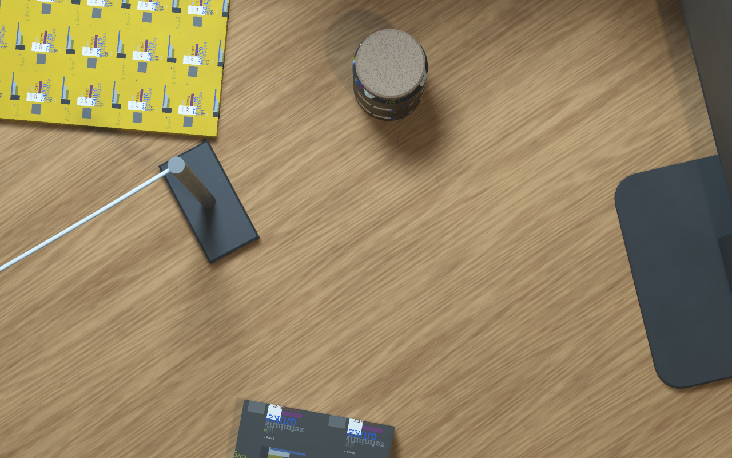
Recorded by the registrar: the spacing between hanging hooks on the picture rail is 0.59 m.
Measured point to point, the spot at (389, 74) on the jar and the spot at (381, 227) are 0.19 m apart.
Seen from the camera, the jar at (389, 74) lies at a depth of 1.69 m.
